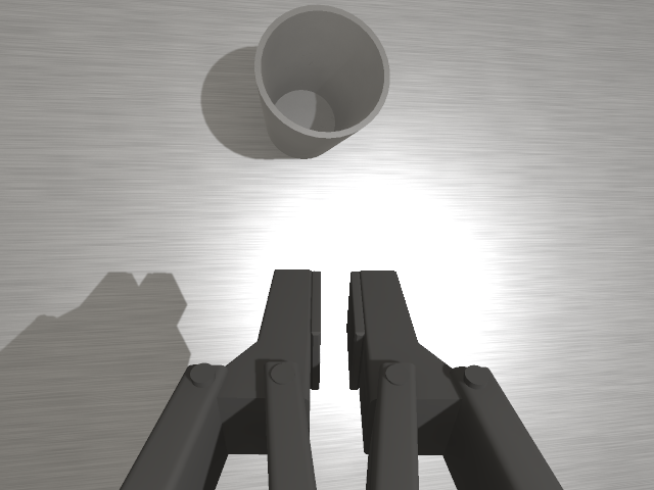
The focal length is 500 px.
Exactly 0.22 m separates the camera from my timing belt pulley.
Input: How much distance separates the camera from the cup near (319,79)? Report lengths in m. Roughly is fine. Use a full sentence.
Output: The distance from the camera to the cup near (319,79) is 0.3 m.
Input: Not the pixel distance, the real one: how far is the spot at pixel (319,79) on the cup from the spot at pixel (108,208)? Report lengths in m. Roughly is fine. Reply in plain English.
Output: Straight-line distance, the spot at pixel (319,79) on the cup to the spot at pixel (108,208): 0.15 m.
